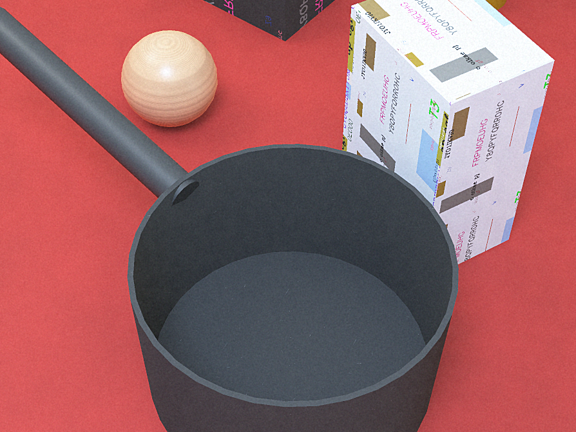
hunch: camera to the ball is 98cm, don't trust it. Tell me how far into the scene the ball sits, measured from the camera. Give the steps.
True size: about 6.5 cm
Edges: (121, 78), (216, 78)
Size in pixels = 216 - 121 = 95 px
Focal length: about 1040 px
Depth = focal length * true size / size in pixels = 1040 * 6.5 / 95 = 71.2 cm
